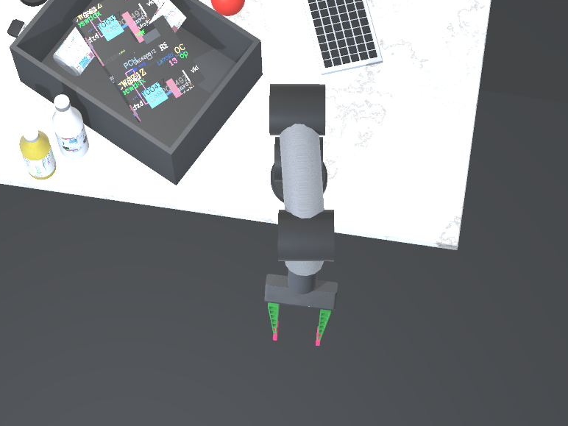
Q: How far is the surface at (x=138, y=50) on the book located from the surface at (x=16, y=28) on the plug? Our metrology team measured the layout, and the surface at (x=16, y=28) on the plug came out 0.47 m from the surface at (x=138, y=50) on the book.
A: 0.47 m
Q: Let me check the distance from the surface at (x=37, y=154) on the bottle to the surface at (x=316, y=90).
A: 1.05 m
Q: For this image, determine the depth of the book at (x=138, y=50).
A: 5.33 m
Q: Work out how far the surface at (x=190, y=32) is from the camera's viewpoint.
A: 5.62 m
